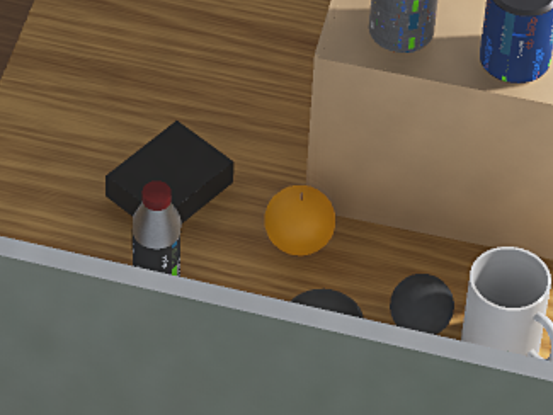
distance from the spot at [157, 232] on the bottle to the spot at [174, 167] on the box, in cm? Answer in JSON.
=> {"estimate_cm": 18}
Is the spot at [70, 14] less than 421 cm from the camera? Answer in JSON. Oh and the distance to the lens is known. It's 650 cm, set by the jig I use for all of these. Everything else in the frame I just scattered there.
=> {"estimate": false}
